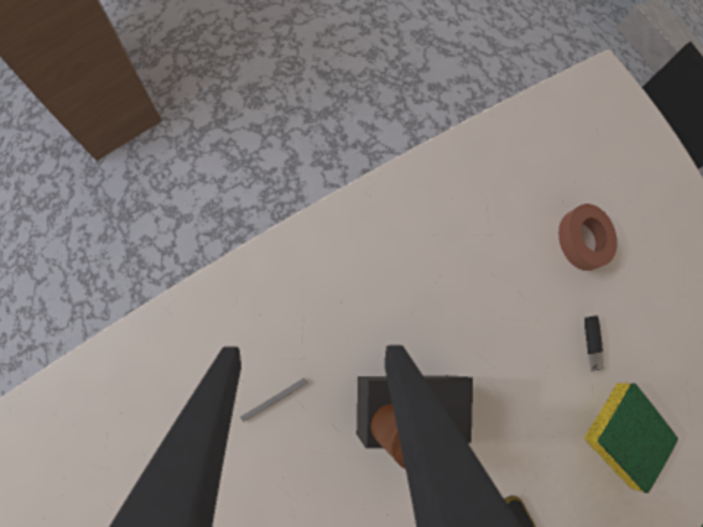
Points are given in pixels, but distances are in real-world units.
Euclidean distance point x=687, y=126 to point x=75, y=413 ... 221.7 centimetres
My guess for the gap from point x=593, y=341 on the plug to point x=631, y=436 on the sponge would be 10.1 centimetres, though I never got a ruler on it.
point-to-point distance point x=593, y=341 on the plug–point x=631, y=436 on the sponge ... 9.5 centimetres
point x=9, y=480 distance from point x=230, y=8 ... 184.1 centimetres
